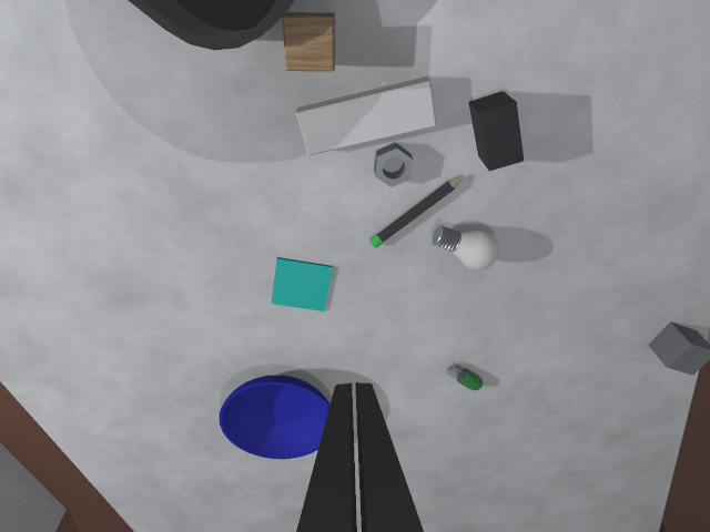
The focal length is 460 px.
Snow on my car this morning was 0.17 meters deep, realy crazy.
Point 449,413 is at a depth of 0.49 meters.
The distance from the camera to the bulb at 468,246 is 0.35 meters.
